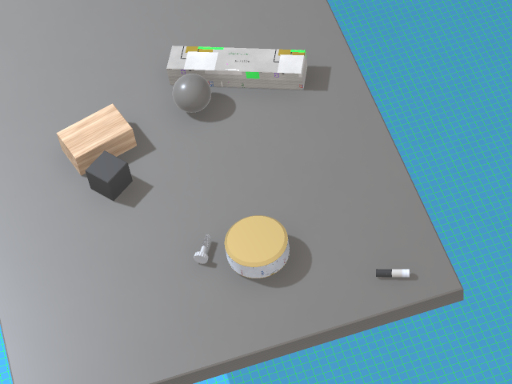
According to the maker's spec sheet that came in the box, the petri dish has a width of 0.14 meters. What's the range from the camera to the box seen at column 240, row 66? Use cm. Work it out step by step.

Real span ≈ 5.7 cm
Edge pixels: (236, 86), (237, 48)
Span in the image = √((237 − 236)² + (86 − 48)²) = 38 px
Focal length ≈ 1460 px
Depth = focal length × real span ÷ span in the image = 1460 × 5.7 ÷ 38 = 219.0 cm
